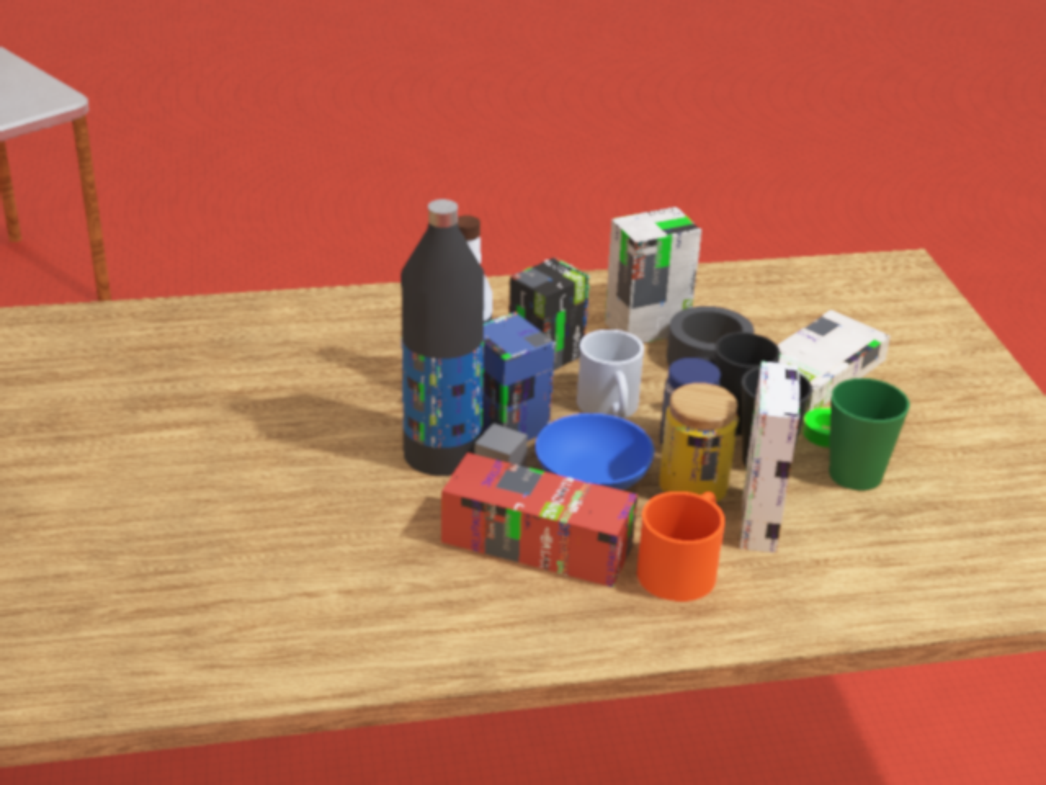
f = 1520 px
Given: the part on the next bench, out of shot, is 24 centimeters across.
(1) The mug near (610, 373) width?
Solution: Width-wise, the mug near (610, 373) comes in at 7 centimeters.
